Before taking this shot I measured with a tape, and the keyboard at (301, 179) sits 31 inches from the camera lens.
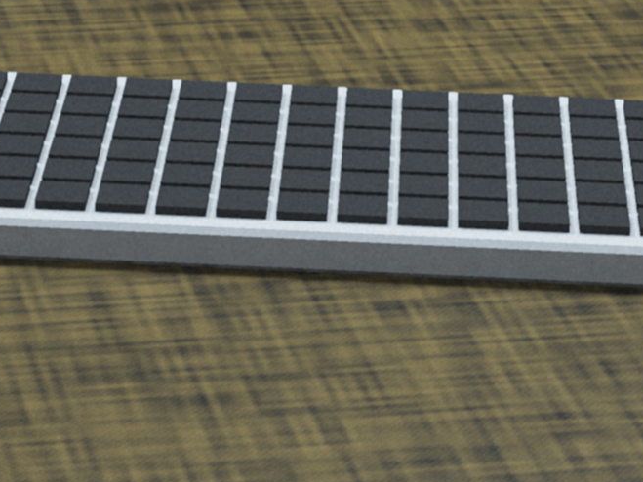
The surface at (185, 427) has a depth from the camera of 27 inches.
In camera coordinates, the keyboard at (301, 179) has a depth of 31 inches.
